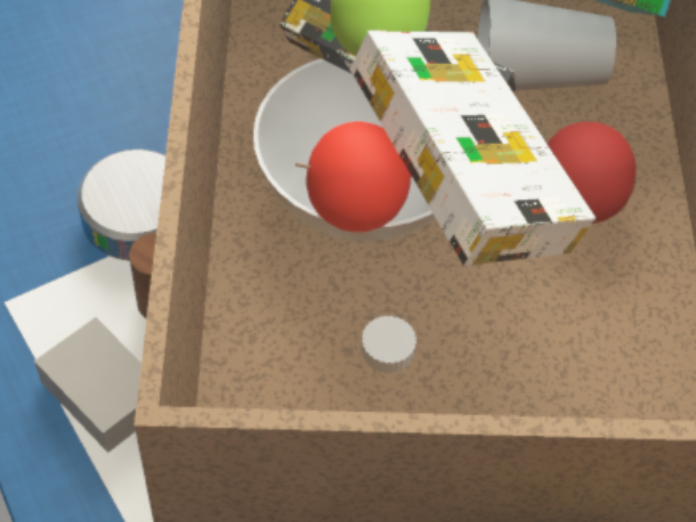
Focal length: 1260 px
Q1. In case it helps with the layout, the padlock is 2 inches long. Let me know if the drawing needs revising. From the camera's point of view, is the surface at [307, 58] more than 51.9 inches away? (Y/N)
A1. N

